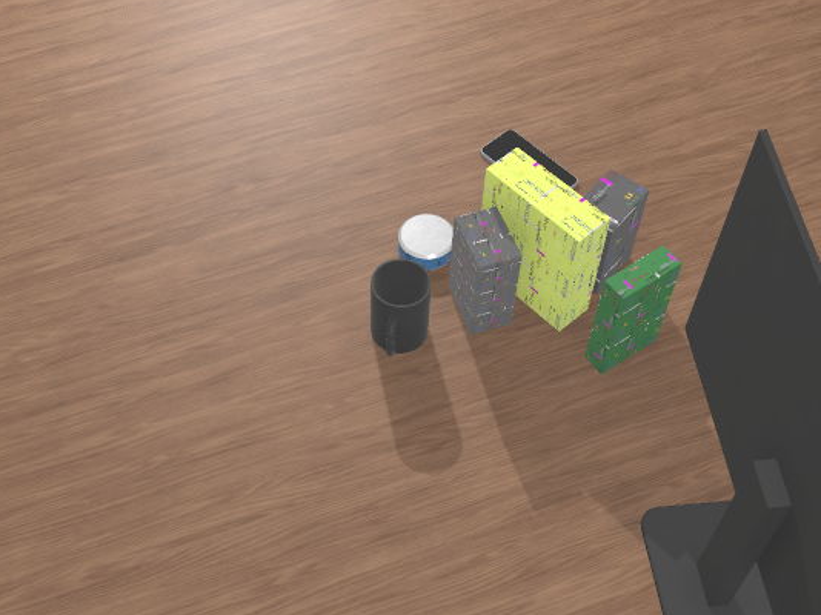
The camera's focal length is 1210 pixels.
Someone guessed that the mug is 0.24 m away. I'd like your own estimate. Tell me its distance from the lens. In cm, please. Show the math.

Physical size ≈ 7.9 cm
Endpoints: (371, 307), (429, 307)
Apparent size = 429 - 371 = 58 px
Depth = focal length * physical size / apparent size = 1210 * 7.9 / 58 = 164.8 cm
